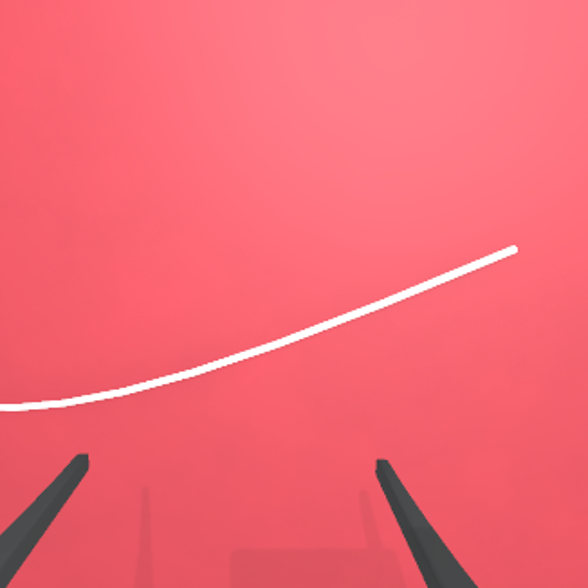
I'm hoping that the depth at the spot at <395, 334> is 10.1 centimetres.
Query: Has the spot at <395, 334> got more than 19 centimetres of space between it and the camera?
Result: yes
